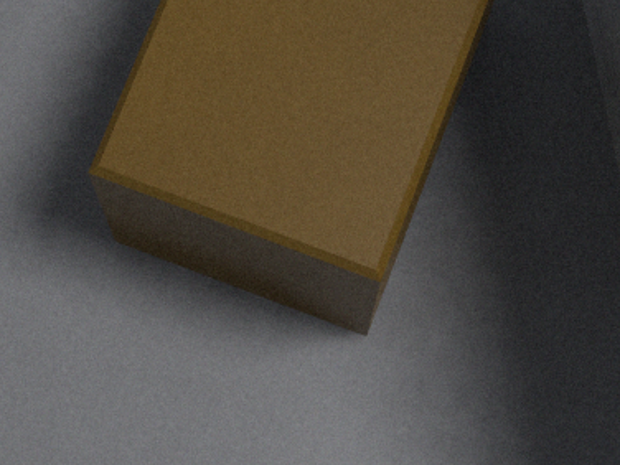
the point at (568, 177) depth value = 23 cm
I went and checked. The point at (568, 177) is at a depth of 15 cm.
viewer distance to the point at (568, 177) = 15 cm
